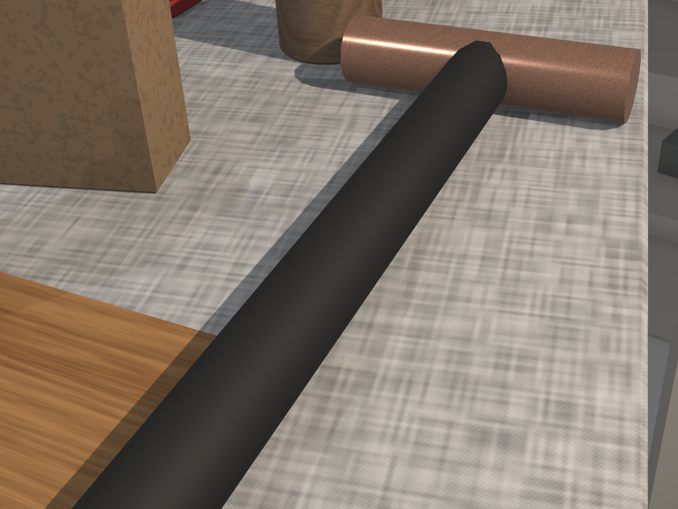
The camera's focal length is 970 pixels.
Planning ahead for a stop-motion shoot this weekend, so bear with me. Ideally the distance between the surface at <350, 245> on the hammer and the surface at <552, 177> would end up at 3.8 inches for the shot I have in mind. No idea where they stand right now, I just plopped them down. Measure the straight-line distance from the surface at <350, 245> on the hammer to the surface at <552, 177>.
3.9 inches
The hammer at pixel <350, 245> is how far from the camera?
10.2 inches
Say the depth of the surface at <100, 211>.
12.8 inches
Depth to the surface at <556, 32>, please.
16.8 inches
